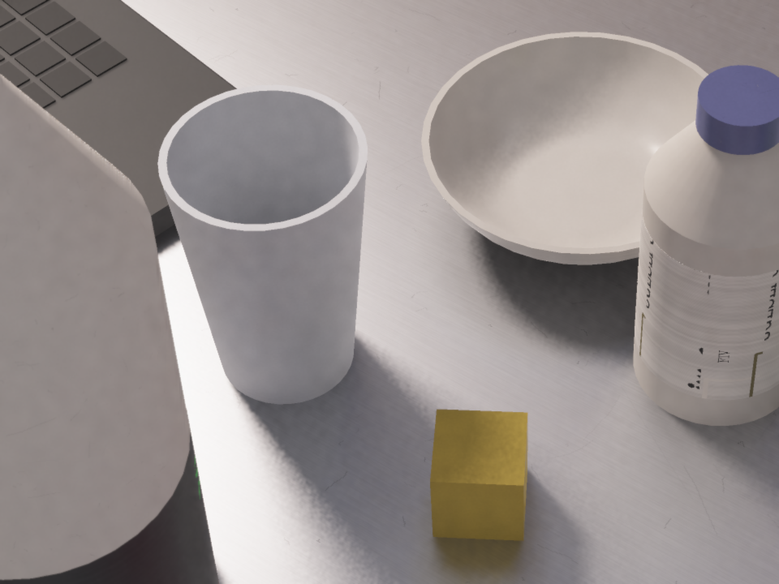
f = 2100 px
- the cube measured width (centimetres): 3.3
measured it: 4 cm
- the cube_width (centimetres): 4
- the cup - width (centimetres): 7.9
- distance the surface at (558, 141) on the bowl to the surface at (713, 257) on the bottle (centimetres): 21.5
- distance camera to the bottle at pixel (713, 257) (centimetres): 86.1
